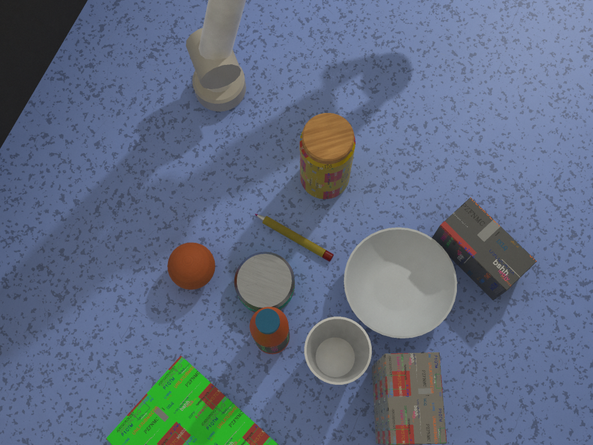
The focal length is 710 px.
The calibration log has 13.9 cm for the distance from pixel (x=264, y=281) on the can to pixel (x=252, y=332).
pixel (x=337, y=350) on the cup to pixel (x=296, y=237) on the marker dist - 22.6 cm
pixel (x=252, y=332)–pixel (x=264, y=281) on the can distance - 13.9 cm
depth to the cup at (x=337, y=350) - 131.2 cm
